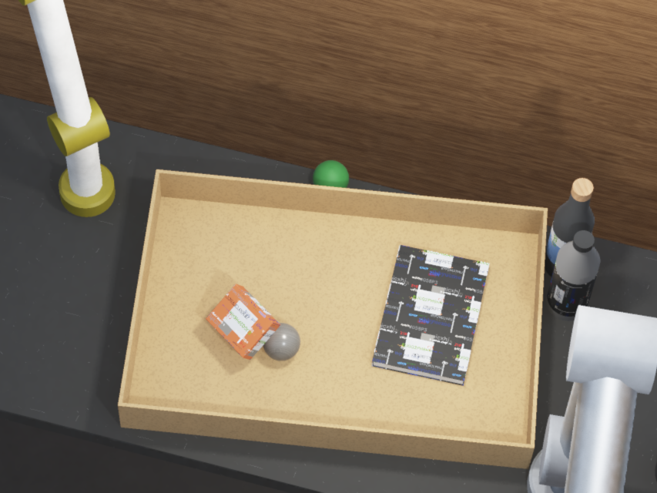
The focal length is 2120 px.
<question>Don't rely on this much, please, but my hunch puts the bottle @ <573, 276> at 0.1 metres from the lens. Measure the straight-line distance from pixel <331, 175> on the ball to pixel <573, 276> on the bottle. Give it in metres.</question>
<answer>That's roughly 0.42 metres.</answer>
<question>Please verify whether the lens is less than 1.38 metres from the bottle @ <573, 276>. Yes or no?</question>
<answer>No</answer>
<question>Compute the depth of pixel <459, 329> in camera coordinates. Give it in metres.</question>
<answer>Pixel <459, 329> sits about 3.18 metres away.</answer>
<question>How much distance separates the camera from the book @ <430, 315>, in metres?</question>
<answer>About 3.19 metres.</answer>
